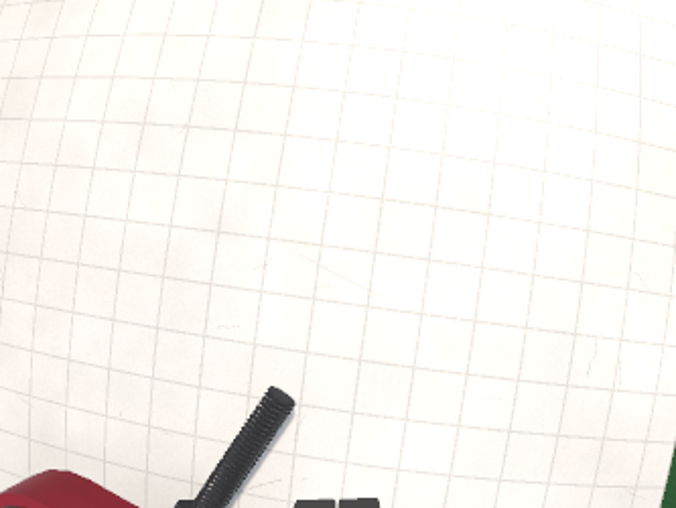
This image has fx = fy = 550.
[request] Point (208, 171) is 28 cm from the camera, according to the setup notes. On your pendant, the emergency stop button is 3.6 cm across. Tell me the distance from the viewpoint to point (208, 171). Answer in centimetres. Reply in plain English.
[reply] Depth: 28 cm.
